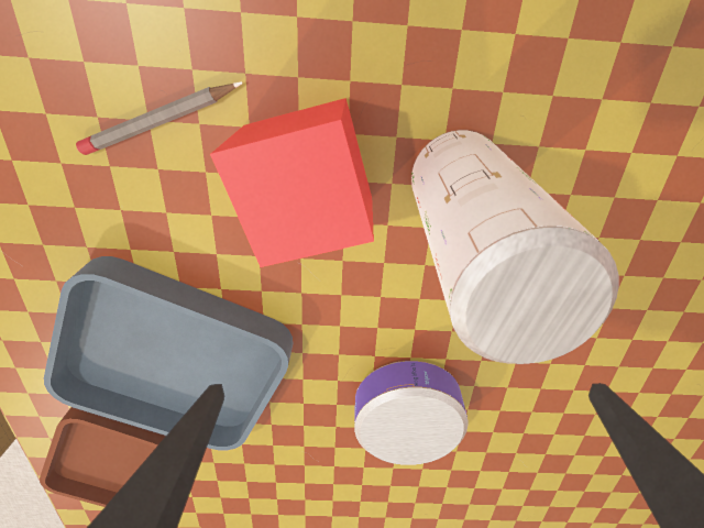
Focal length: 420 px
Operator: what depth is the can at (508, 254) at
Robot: ~11.8 centimeters
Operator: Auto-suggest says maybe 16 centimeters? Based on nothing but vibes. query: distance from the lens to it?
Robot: ~11.8 centimeters
